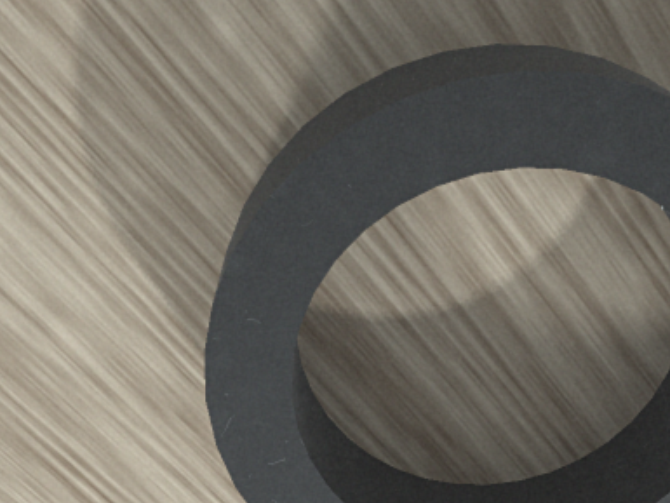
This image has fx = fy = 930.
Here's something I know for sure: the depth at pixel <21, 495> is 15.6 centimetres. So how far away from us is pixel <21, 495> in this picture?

15.6 centimetres

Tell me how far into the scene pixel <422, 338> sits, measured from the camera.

14.6 centimetres

